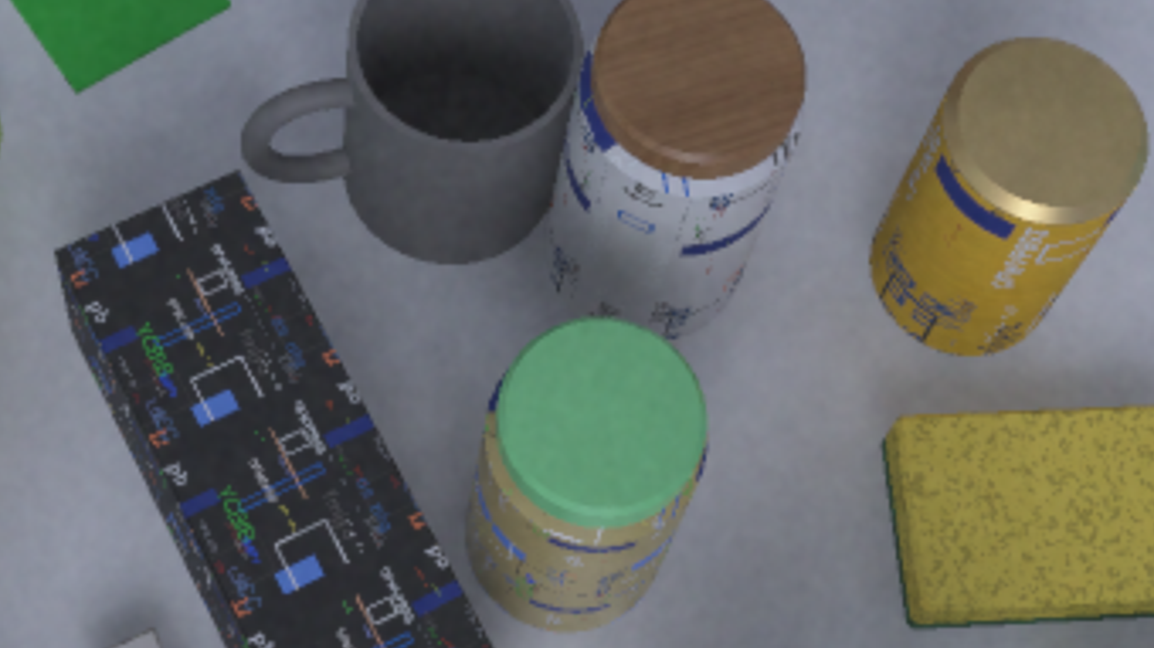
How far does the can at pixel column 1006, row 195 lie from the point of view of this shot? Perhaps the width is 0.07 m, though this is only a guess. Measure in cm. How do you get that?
Actual span ≈ 6.1 cm
Edges: (919, 150), (1092, 244)
Span in the image = √((1092 - 919)² + (244 - 150)²) = 197 px
Focal length ≈ 2510 px
Distance = focal length × actual span / span in the image = 2510 × 6.1 / 197 = 77.7 cm
